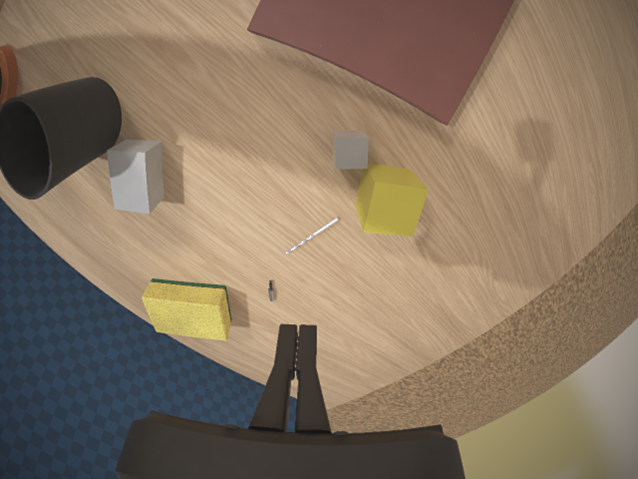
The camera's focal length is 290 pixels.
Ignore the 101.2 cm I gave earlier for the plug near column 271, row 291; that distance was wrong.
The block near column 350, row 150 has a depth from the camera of 23.1 cm.
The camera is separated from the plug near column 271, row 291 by 34.6 cm.
